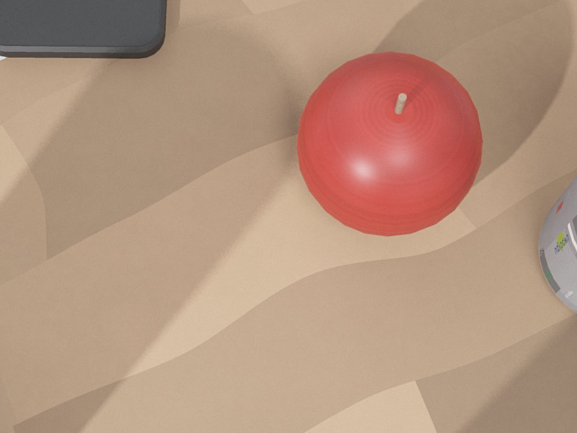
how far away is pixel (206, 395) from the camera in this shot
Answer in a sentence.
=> Measured from the camera, pixel (206, 395) is 370 mm away.
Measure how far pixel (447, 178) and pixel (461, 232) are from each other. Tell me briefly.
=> Straight-line distance, pixel (447, 178) to pixel (461, 232): 49 mm.
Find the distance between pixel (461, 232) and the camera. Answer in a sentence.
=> Pixel (461, 232) sits 390 mm from the camera.
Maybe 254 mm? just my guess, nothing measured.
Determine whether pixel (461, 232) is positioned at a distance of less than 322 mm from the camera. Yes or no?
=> no
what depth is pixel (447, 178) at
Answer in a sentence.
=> The camera is separated from pixel (447, 178) by 345 mm.
